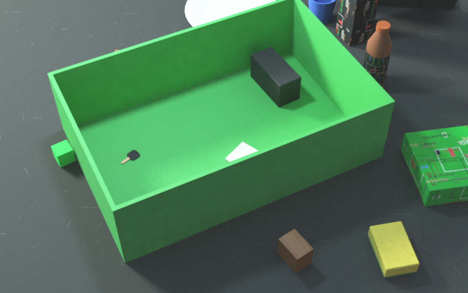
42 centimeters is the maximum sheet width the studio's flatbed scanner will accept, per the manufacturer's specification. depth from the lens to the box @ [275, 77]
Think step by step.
Physical size ~ 8.8 cm
Opposite edges: (261, 88), (288, 64)
Size in the image = sqrt((288 - 261)**2 + (88 - 64)**2) = 36 px
Focal length ~ 680 px
Depth = focal length * physical size / size in the image = 680 * 8.8 / 36 = 166.2 cm
